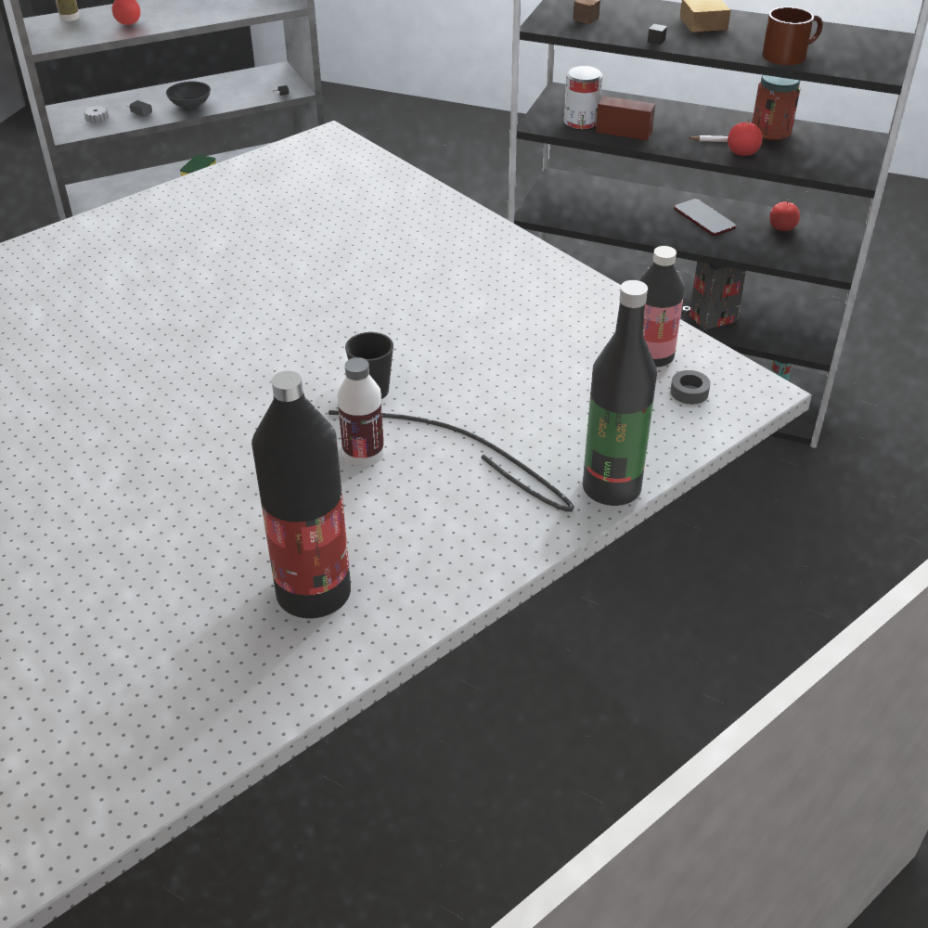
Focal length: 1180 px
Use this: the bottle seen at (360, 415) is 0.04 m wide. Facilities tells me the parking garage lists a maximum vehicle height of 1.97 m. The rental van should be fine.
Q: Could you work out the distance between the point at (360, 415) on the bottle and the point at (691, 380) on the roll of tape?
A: I get 0.37 m.
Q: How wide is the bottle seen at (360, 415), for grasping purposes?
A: 0.04 m wide.
